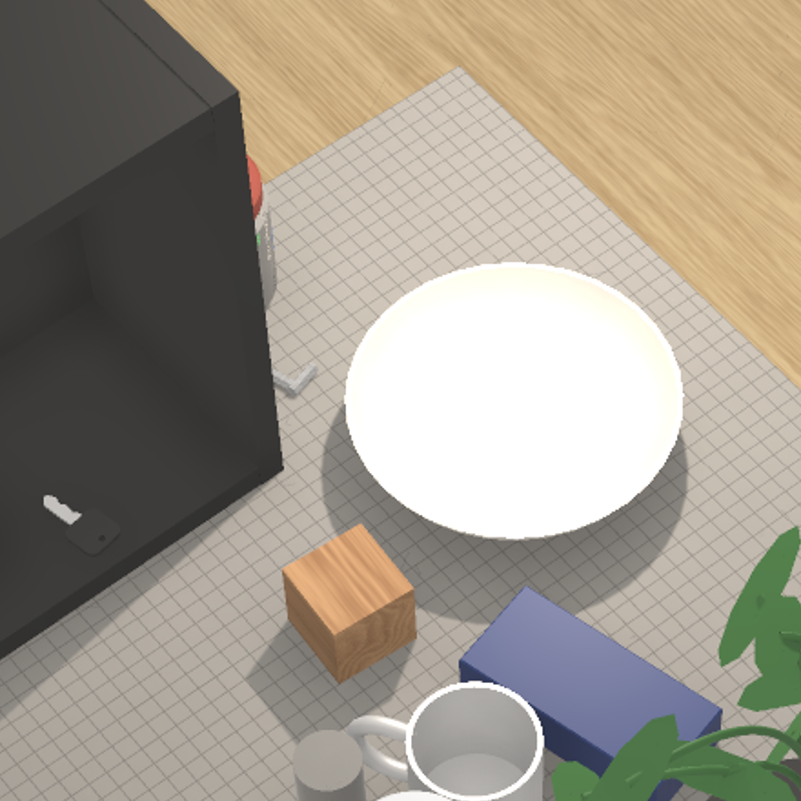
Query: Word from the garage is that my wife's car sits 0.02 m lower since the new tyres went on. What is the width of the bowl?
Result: 0.19 m
